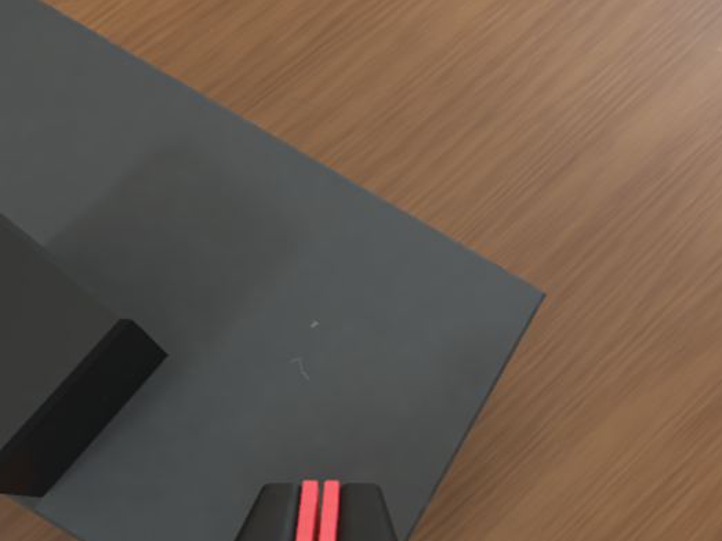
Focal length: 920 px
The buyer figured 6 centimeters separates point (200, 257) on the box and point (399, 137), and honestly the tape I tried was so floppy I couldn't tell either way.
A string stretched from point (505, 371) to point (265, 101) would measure 10.7 centimeters.
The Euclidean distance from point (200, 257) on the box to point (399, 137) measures 10.9 centimeters.
